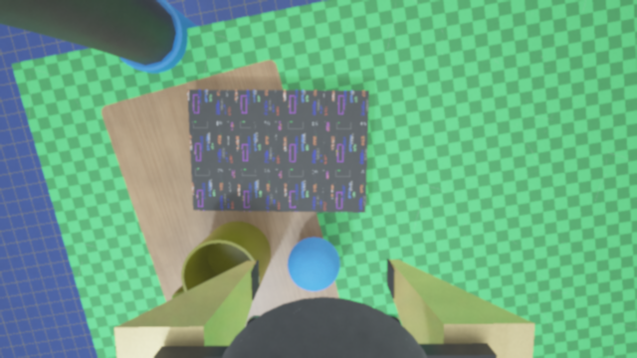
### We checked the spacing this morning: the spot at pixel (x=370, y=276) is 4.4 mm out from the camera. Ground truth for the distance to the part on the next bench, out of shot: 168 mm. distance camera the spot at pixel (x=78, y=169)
457 mm

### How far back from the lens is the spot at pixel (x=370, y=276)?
About 469 mm, going by the photo. Is 4.4 mm a typo?

